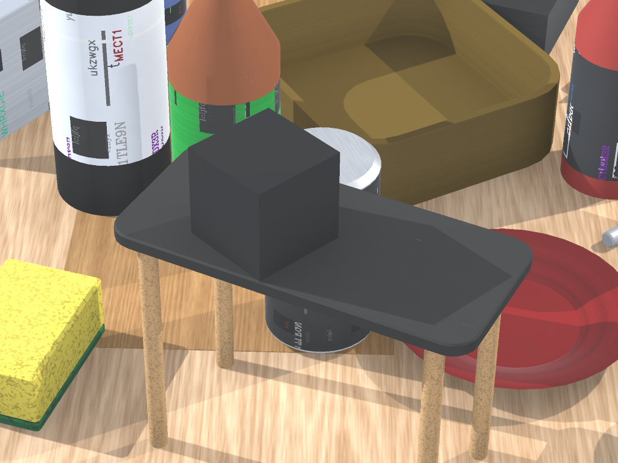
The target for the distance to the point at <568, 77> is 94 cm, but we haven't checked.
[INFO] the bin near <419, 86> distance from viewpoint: 129.3 cm
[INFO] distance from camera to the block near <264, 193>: 85.6 cm
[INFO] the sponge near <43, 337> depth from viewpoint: 101.4 cm
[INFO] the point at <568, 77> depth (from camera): 131.1 cm
